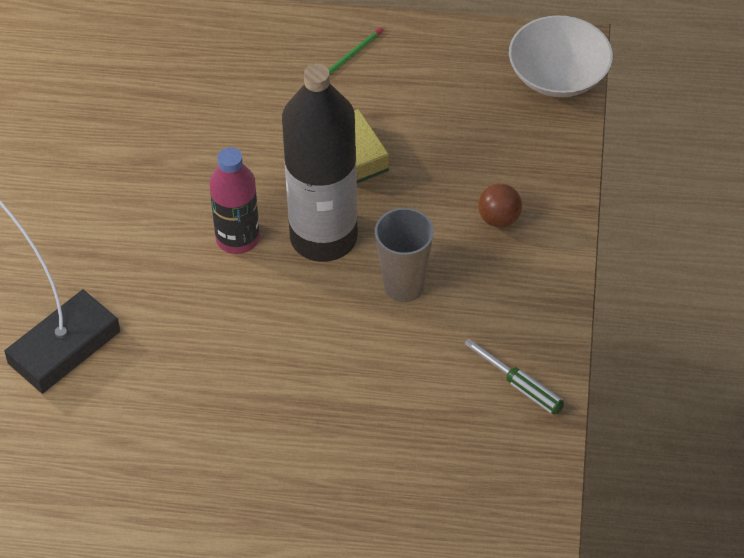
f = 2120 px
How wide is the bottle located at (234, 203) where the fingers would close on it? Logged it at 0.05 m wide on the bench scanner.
0.05 m
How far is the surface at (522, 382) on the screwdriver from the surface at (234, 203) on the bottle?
around 0.38 m
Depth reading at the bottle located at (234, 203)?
around 2.36 m
